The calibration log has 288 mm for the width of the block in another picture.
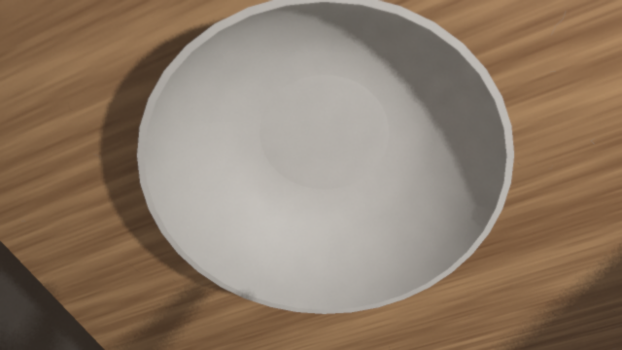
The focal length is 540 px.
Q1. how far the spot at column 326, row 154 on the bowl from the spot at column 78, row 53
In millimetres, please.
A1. 127 mm

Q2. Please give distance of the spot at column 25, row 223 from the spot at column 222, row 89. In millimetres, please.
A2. 151 mm

